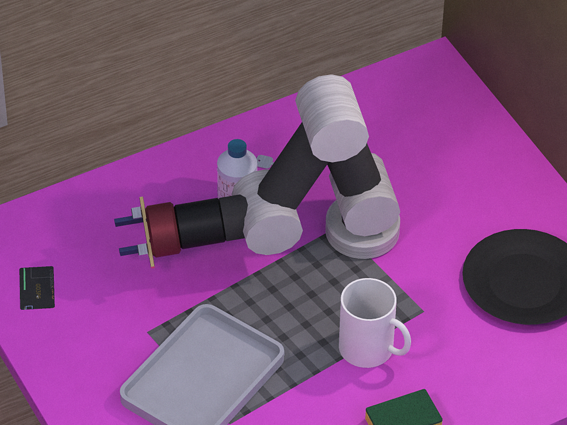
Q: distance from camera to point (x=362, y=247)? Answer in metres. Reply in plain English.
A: Depth: 4.05 meters.
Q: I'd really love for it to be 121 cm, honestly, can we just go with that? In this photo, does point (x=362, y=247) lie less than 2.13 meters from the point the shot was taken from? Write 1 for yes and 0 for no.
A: 0
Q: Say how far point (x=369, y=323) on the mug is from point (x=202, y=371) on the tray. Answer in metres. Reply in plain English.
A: My estimate is 0.27 meters.
